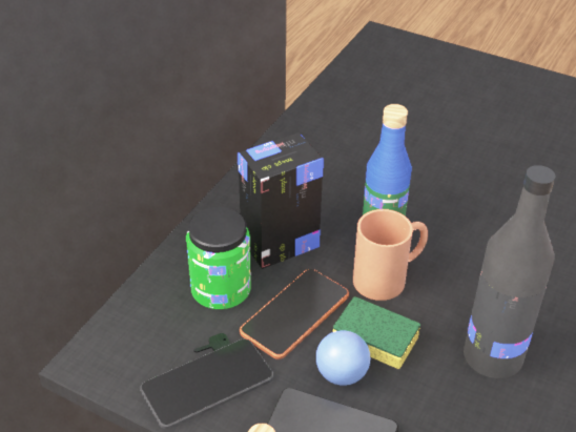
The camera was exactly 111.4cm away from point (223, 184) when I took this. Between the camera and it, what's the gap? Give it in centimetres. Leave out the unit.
111.4
